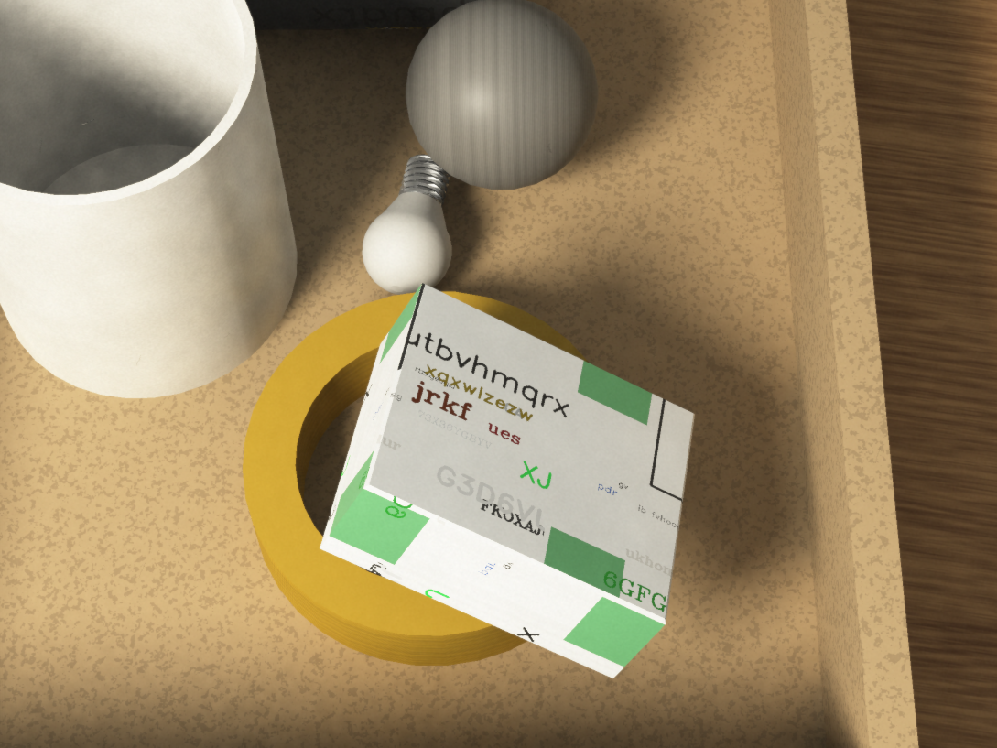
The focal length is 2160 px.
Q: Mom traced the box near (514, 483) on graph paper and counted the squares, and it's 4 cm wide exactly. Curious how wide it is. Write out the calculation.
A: Real size ~ 4.0 cm, as given
So the width is 4.0 cm.
